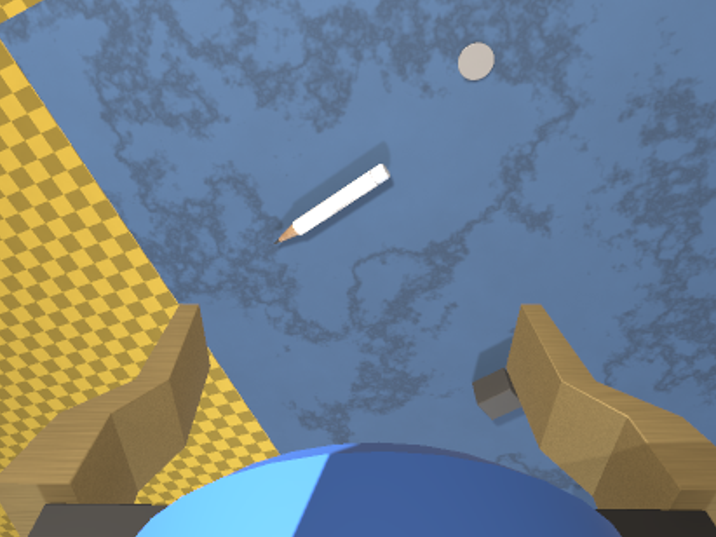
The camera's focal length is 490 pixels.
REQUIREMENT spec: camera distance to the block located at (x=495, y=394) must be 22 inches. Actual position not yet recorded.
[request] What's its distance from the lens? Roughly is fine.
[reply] The block located at (x=495, y=394) is at a depth of 19 inches.
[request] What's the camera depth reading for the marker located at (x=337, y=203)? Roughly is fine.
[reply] The z-distance from the camera to the marker located at (x=337, y=203) is 16 inches.
